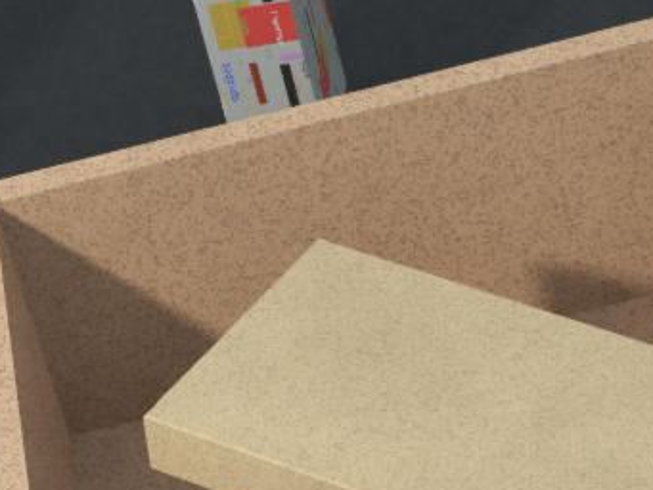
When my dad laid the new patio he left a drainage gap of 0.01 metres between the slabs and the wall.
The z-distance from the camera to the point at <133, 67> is 1.84 metres.
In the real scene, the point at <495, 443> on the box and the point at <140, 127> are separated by 0.4 metres, point to point.
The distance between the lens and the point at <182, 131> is 1.8 metres.
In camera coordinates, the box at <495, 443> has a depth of 1.45 metres.
